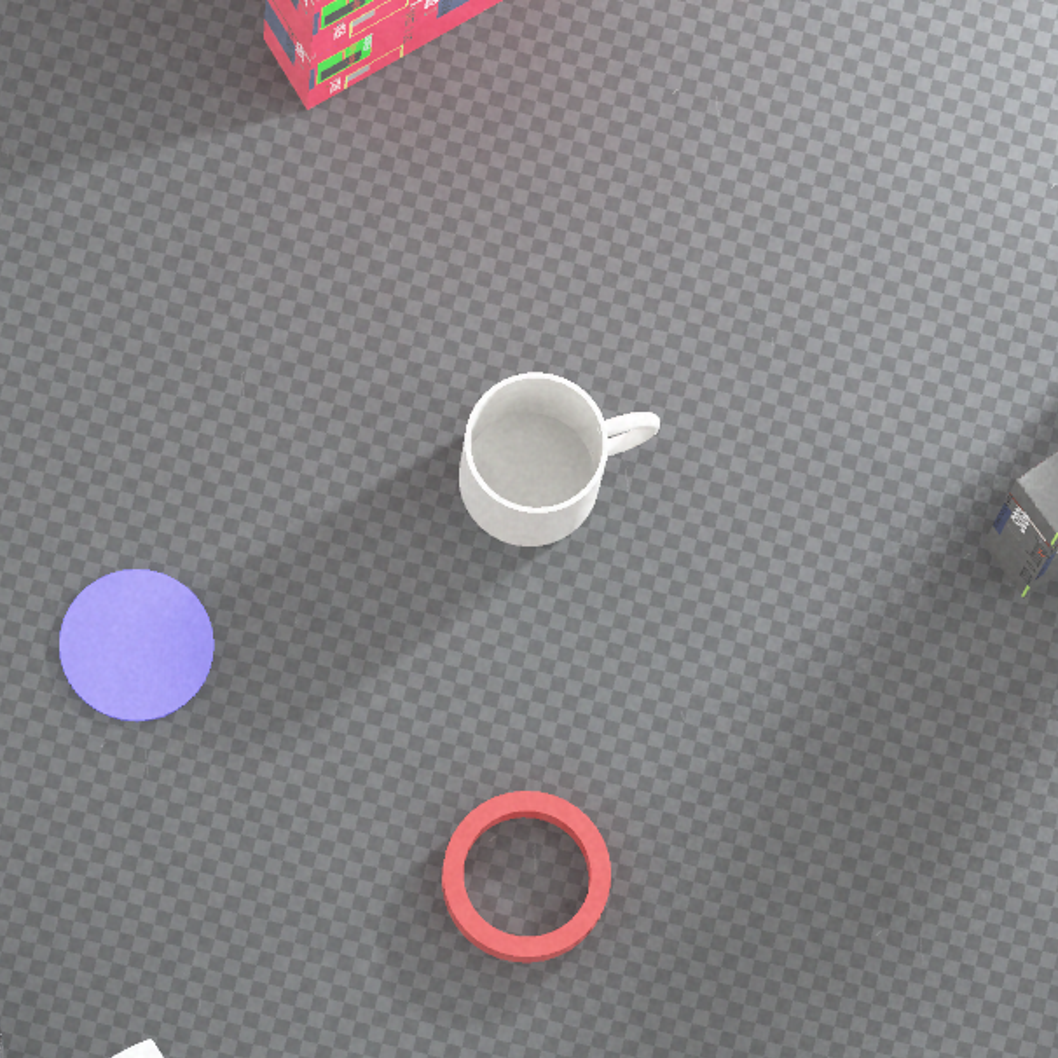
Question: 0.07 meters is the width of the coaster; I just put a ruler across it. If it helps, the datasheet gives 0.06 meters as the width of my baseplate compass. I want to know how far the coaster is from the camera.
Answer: 3.53 meters.

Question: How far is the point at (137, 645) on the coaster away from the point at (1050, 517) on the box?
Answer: 0.43 meters.

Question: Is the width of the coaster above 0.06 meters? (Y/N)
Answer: Y.

